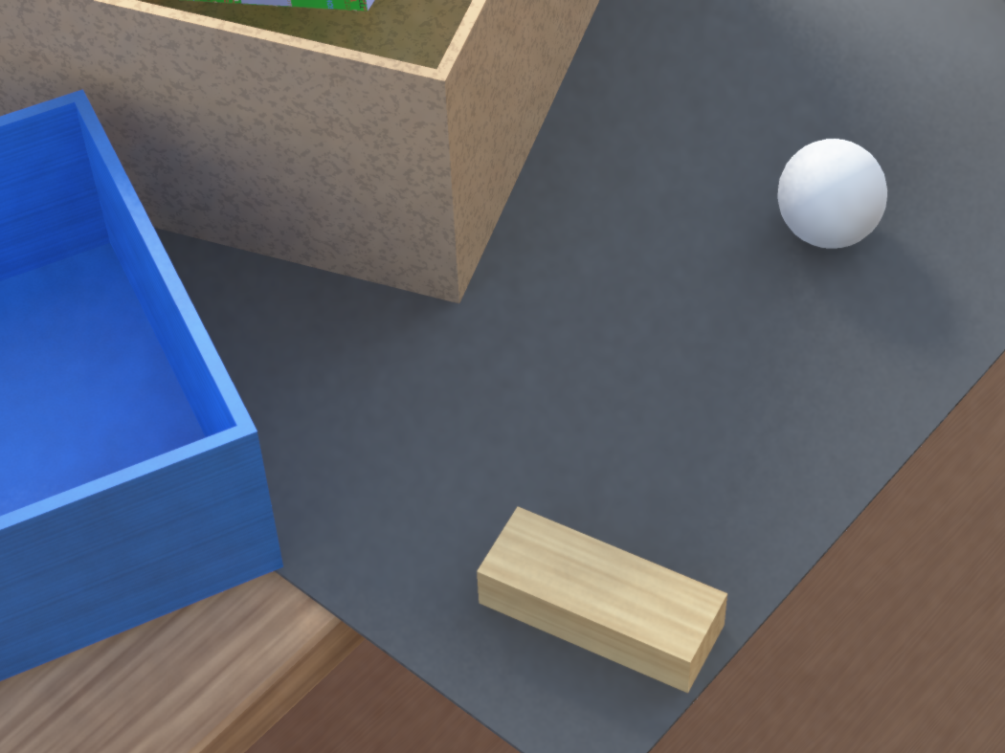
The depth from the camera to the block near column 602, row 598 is 29.2 inches.
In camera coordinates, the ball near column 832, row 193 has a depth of 32.9 inches.
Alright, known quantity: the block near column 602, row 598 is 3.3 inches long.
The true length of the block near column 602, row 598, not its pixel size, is 3.3 inches.
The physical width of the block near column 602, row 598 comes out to 1.4 inches.
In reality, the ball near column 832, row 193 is 1.7 inches wide.
